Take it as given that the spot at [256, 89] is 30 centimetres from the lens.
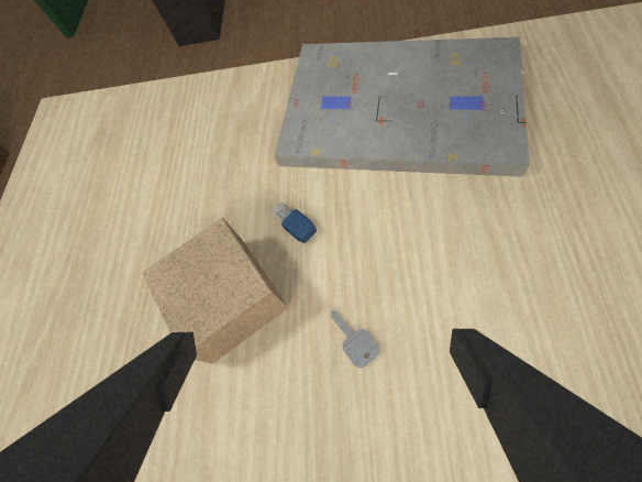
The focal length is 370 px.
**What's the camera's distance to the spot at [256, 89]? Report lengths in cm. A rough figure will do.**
30 centimetres.

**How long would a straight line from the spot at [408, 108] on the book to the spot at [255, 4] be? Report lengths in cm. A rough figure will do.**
140 centimetres.

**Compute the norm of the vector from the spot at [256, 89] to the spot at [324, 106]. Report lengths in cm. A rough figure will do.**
7 centimetres.

